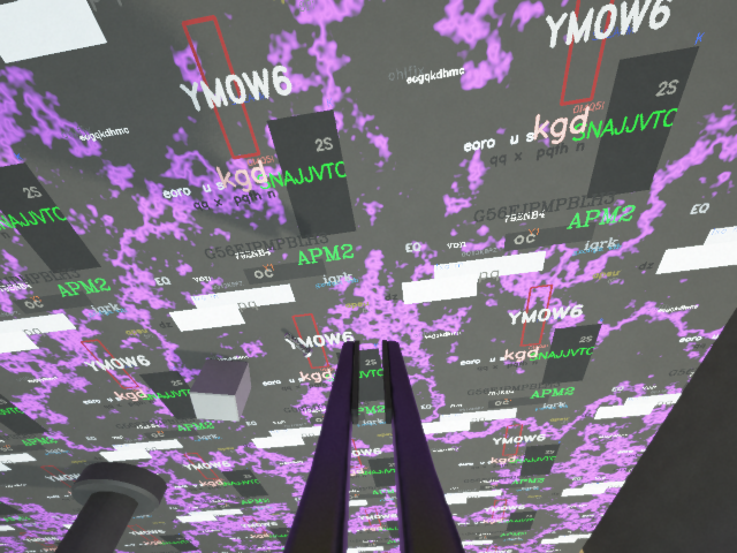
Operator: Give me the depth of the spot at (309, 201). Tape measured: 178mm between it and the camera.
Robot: 178mm.
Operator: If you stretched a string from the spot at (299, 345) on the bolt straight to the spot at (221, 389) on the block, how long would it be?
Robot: 64mm.
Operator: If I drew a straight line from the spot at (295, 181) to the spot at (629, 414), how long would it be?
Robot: 360mm.
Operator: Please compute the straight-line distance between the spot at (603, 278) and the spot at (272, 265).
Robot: 220mm.
